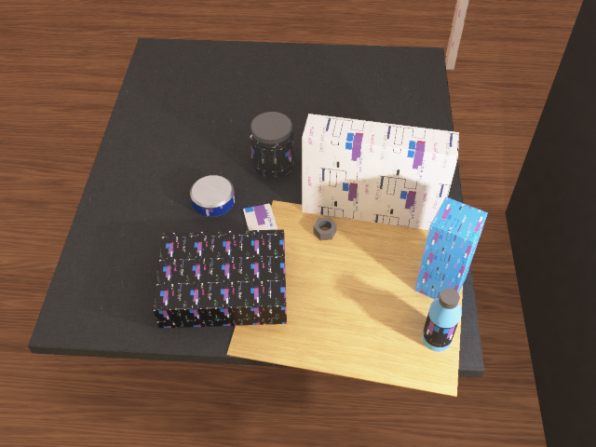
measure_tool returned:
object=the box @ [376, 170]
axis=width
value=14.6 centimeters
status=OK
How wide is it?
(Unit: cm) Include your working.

True span = 14.6 cm (given)
There's nothing to calculate: the width is 14.6 cm.
